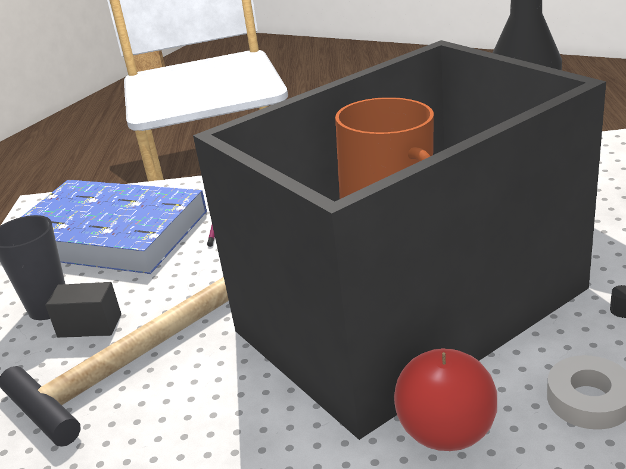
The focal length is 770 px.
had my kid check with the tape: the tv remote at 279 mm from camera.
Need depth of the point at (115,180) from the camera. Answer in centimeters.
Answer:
279.5 centimetres.
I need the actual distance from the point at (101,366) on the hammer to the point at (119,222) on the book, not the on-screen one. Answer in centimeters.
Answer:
25.7 centimetres.
